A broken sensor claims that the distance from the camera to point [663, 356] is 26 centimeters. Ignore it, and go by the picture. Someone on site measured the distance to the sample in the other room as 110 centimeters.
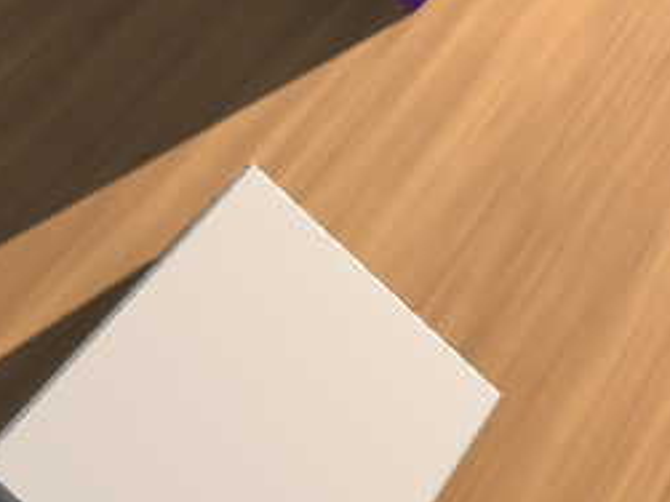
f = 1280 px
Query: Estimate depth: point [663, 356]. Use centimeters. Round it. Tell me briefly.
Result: The distance between the lens and point [663, 356] is 28 centimeters.
